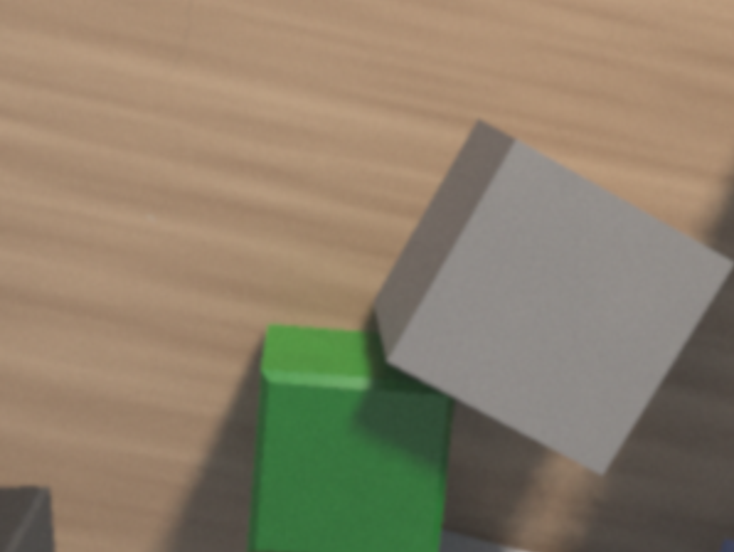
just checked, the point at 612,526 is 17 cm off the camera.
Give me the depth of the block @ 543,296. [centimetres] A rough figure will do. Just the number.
13
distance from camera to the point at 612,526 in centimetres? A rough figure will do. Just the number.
17
